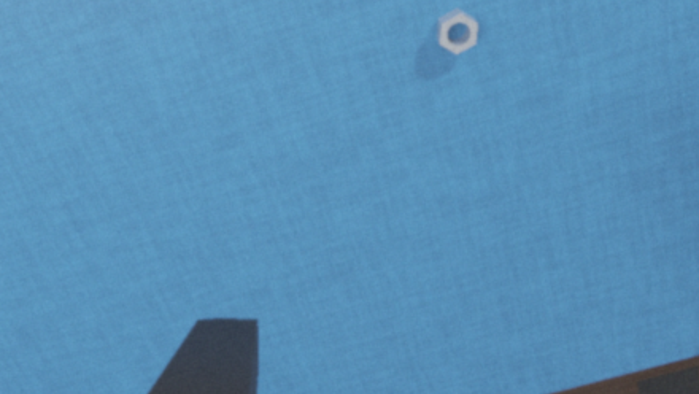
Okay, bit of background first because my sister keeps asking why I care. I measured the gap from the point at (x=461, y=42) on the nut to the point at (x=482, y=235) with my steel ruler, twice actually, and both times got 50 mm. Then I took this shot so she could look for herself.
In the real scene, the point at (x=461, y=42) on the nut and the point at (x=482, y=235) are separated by 50 mm, point to point.
